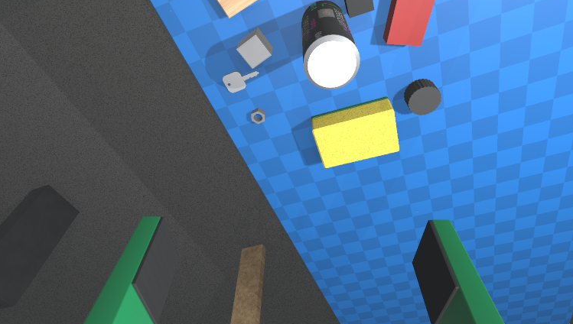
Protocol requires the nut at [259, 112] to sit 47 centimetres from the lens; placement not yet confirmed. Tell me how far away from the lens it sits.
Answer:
48 centimetres
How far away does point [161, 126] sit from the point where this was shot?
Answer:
157.9 centimetres
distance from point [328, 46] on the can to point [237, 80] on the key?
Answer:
19.5 centimetres
